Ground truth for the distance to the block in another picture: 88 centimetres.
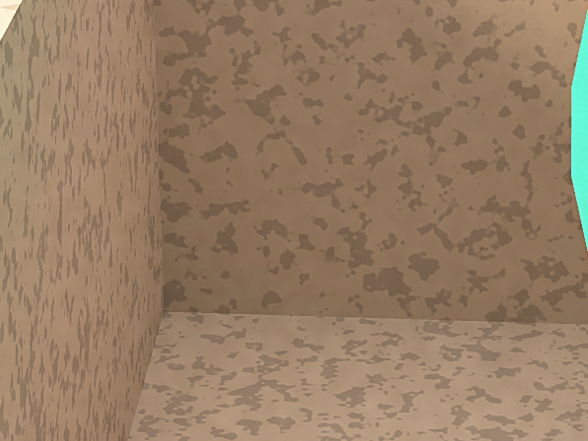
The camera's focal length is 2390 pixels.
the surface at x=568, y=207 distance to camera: 49 centimetres
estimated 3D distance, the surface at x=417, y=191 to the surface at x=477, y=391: 4 centimetres
